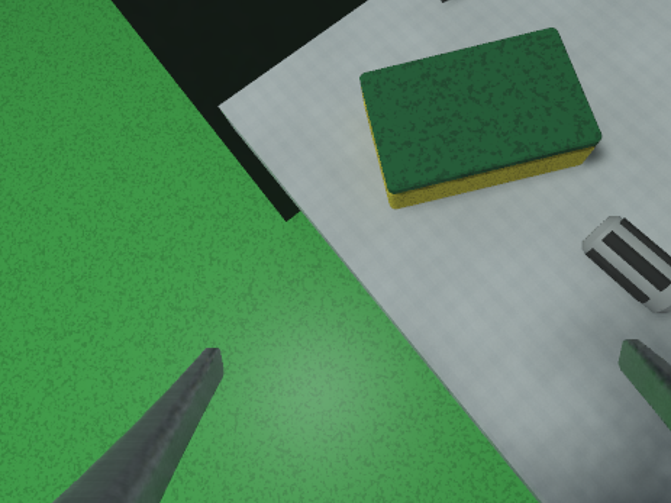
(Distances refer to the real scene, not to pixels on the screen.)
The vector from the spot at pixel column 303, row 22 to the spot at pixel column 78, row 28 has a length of 1.153m.
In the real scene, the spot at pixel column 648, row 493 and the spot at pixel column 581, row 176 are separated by 0.156m, point to point.
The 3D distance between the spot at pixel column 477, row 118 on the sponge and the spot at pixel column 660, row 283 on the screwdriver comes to 0.115m.
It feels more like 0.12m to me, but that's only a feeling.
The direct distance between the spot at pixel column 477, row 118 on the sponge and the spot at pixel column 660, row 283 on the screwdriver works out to 0.115m.
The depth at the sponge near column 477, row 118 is 0.223m.
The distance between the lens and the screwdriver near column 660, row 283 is 0.19m.
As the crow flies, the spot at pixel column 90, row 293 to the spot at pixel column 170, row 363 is 0.297m.
